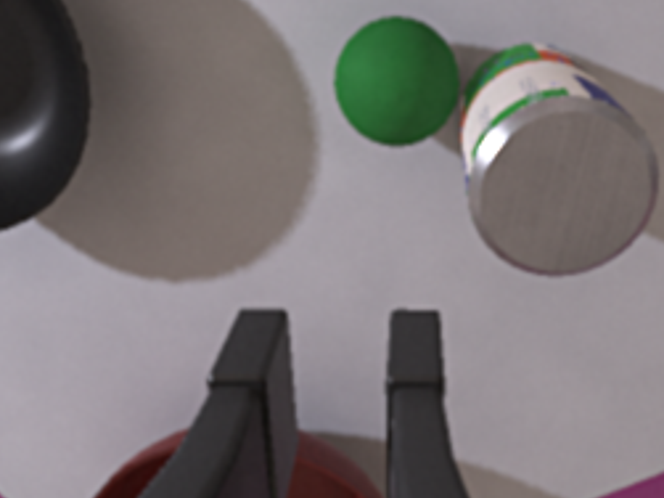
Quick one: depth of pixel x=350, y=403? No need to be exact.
0.43 metres
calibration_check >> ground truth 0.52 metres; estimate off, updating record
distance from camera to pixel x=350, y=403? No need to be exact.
0.52 metres
